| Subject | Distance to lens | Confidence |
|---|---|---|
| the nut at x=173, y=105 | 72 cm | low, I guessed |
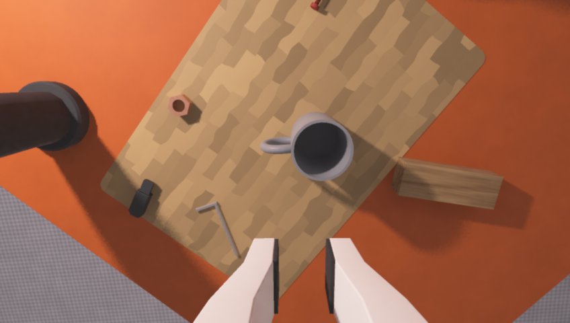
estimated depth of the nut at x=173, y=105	43.9 cm
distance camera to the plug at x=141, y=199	46.2 cm
